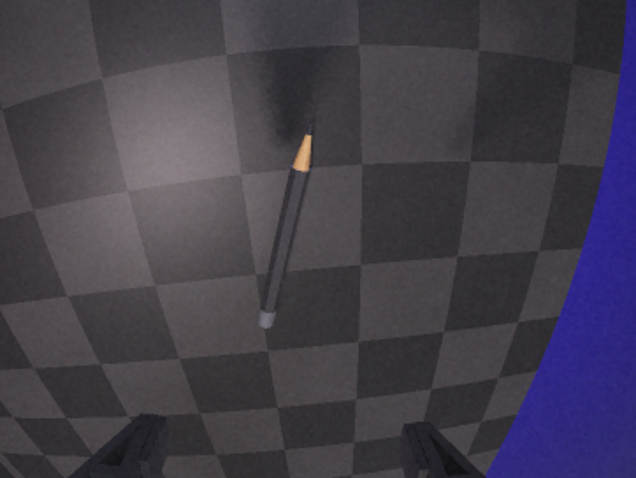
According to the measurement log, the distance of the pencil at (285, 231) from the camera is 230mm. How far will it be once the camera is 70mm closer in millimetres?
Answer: 160mm.
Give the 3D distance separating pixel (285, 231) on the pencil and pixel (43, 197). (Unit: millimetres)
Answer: 146mm.
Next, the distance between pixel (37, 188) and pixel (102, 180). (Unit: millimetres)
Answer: 44mm.
